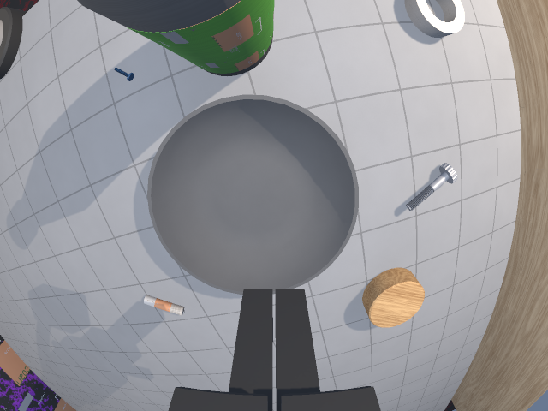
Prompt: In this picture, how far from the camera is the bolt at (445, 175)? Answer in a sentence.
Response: Along the camera's viewing axis, the bolt at (445, 175) is 186 millimetres out.

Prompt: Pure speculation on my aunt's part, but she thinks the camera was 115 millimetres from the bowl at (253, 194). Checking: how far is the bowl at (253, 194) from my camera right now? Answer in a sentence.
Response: In camera coordinates, the bowl at (253, 194) has a depth of 200 millimetres.

